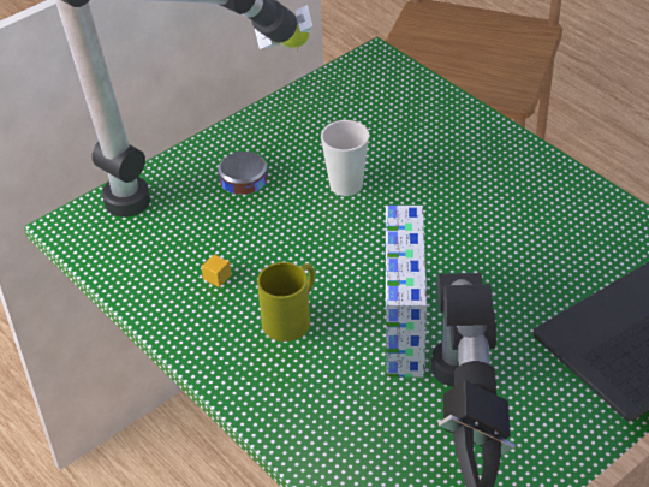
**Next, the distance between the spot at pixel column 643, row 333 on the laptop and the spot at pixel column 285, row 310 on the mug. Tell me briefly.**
~55 cm

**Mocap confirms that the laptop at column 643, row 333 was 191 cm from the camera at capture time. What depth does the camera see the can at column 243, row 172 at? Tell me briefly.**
That's 219 cm.

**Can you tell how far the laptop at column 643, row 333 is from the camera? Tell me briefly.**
The depth is 191 cm.

